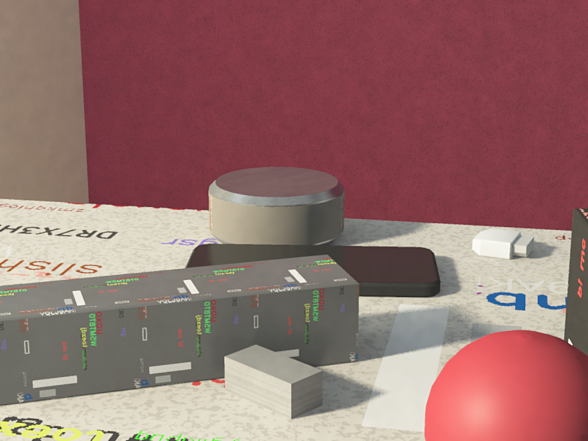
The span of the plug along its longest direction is 3.6 centimeters.
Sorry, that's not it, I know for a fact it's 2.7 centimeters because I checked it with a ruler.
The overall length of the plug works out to 2.7 centimeters.
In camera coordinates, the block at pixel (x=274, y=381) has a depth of 36.4 centimeters.
